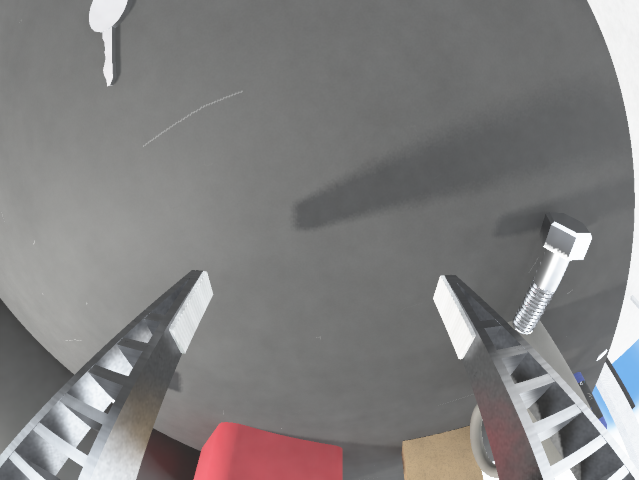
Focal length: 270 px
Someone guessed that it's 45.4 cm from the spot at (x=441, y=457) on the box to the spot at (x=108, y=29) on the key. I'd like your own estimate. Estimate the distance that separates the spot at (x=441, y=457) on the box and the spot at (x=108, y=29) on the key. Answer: Looks like 43.5 cm.
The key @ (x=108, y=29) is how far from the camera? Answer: I'd estimate 6.3 cm.
